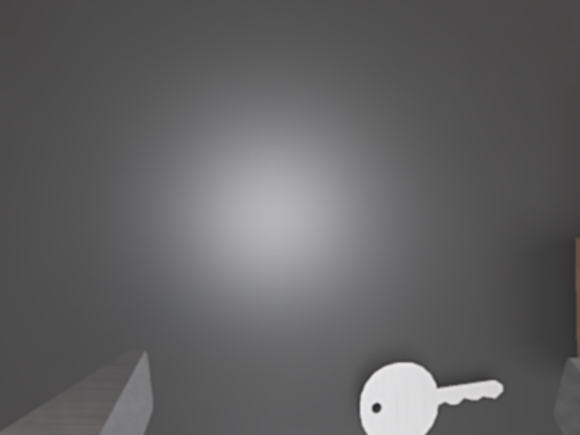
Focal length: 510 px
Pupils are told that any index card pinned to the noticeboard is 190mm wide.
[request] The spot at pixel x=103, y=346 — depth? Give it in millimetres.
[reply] Its depth is about 152mm.
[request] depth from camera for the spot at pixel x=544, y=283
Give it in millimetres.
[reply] 185mm, roughly.
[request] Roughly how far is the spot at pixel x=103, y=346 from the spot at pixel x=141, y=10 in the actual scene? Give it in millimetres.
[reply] Roughly 100mm.
